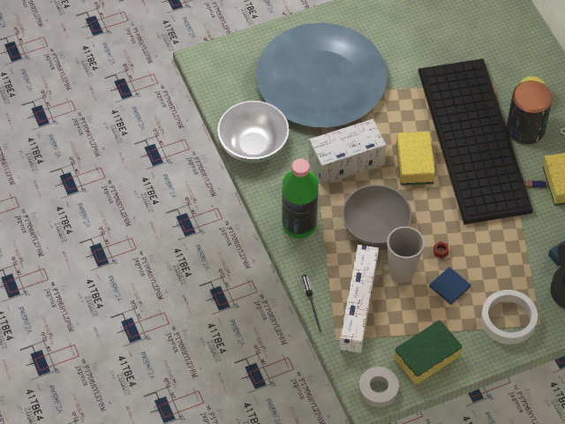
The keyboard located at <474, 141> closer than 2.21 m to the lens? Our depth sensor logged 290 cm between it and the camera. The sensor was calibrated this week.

no

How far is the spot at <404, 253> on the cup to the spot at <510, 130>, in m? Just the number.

0.31

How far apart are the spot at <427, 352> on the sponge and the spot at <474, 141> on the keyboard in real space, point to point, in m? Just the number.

0.42

